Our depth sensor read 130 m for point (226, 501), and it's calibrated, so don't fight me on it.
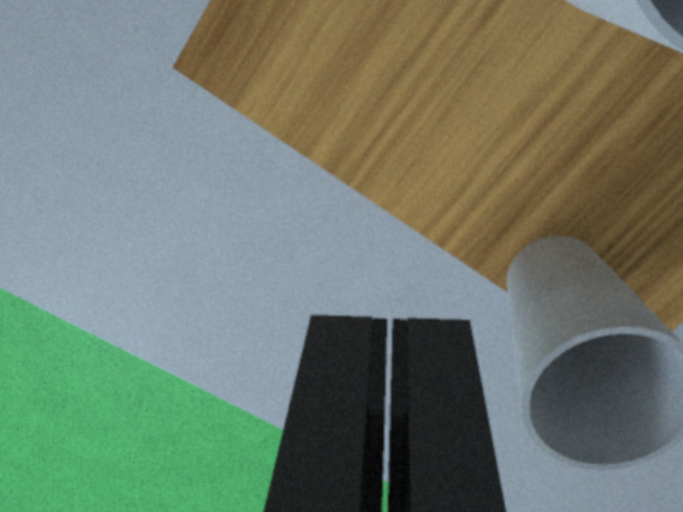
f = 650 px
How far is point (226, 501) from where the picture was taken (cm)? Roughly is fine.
It looks closer to 129 centimetres, so I'd double-check that 130 m.
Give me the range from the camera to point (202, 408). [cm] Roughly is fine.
119 centimetres
